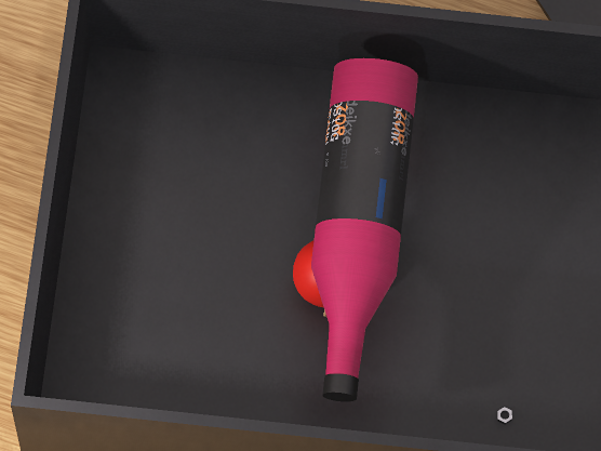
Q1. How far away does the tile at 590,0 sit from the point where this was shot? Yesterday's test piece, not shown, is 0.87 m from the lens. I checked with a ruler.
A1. roughly 3.93 m

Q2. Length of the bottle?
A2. roughly 0.31 m

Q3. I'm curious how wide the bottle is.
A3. roughly 0.07 m

